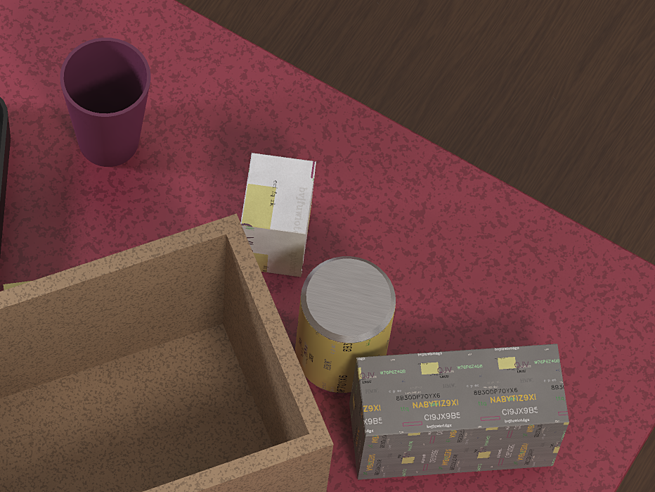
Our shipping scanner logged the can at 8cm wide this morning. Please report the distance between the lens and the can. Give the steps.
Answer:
True span: about 8.0 cm, as given
Endpoints: (298, 318), (390, 331)
Apparent span = sqrt((390 - 298)^2 + (331 - 318)^2) = 93 px
Focal length: about 2530 px
Distance from the camera = focal length * true span / apparent span = 2530 * 8.0 / 93 = 217.6 cm
